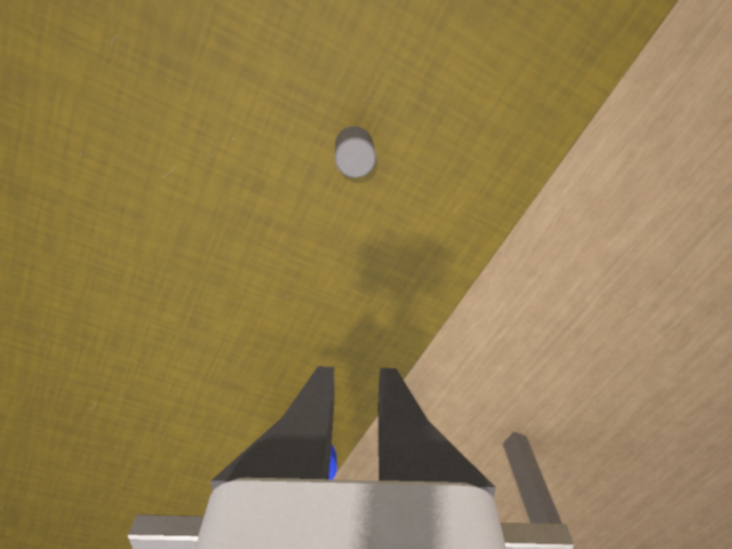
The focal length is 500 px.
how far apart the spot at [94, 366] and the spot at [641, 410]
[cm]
Approx. 186.9 cm.

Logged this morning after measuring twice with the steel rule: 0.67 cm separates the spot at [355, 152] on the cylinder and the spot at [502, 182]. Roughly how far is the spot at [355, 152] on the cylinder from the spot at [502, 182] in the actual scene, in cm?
Roughly 13.6 cm. The 0.67 cm figure must have the wrong number or unit.

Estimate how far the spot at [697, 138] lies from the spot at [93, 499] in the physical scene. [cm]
Approx. 150.7 cm.

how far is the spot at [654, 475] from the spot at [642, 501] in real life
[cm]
Approx. 17.2 cm.

